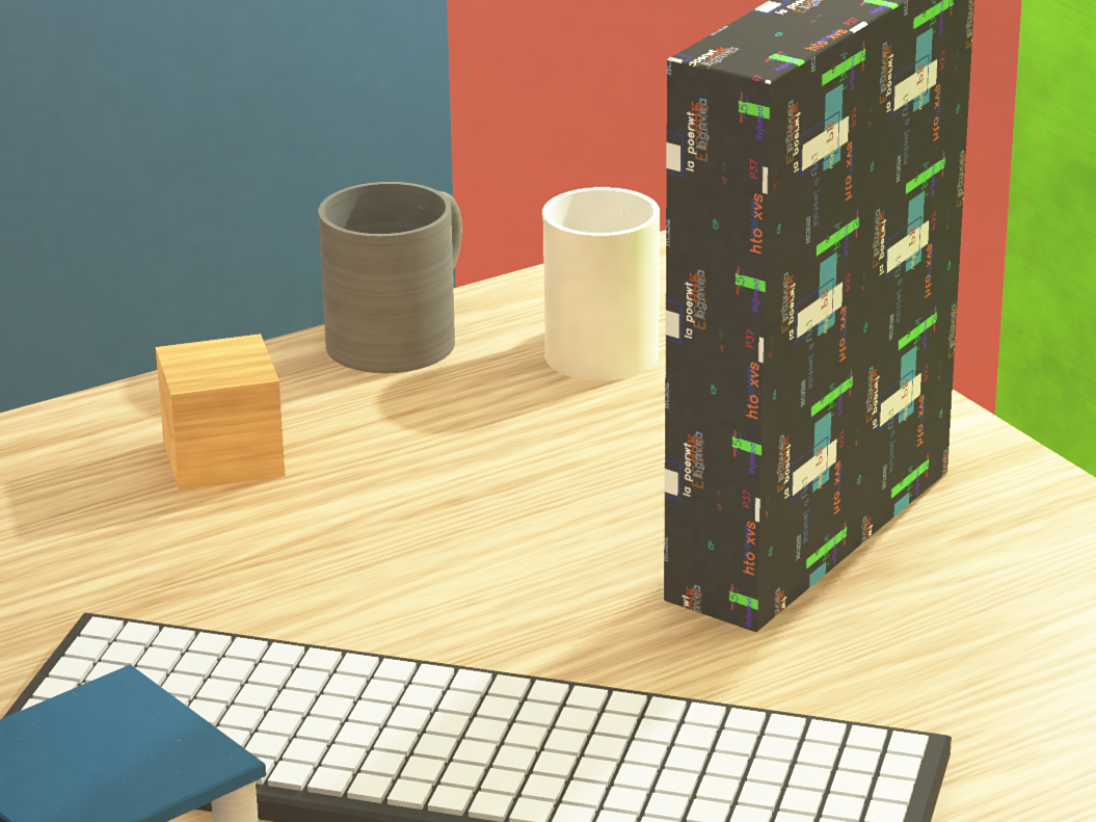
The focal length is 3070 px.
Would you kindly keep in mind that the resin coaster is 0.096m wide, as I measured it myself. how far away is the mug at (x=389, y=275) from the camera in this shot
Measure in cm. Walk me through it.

Physical size ≈ 7.5 cm
Edges: (322, 277), (452, 277)
Apparent size = 452 − 322 = 130 px
Distance = focal length × physical size ÷ apparent size = 3070 × 7.5 ÷ 130 = 177.1 cm
